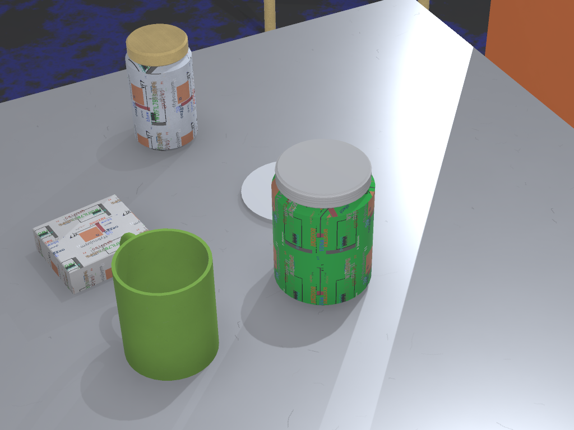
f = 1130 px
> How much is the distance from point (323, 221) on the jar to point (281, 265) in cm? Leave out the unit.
8
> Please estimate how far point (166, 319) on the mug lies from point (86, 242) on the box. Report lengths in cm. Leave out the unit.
17
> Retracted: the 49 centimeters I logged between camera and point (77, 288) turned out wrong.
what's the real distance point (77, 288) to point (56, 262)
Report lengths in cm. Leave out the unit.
3
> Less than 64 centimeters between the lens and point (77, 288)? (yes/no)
no
